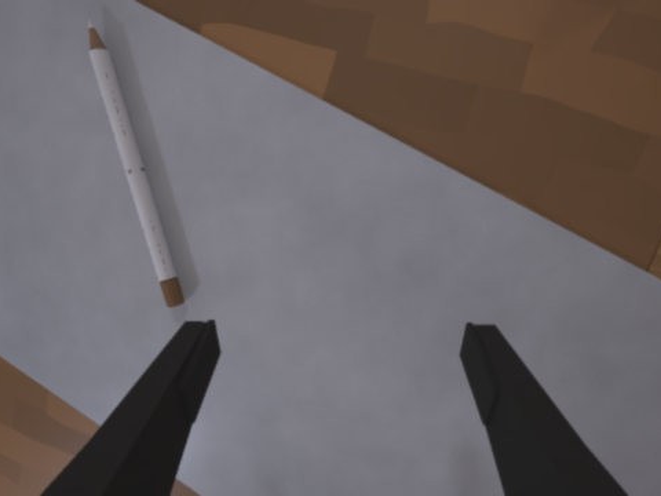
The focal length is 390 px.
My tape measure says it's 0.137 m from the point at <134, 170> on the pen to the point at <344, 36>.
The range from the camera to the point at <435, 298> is 0.204 m.
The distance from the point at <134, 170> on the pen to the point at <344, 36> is 0.137 m.
